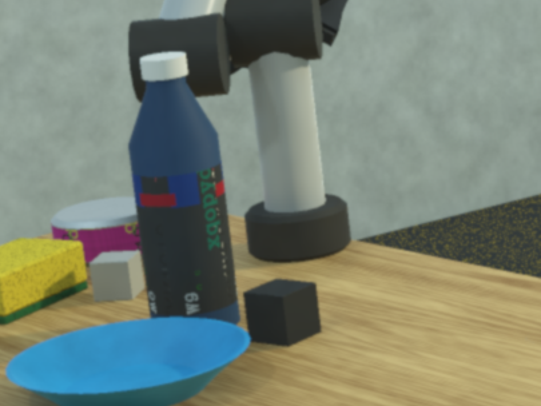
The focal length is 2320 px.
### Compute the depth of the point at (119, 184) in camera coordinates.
about 4.58 metres

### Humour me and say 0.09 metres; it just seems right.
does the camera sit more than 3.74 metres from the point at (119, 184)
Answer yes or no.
yes

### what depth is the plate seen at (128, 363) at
about 1.48 metres

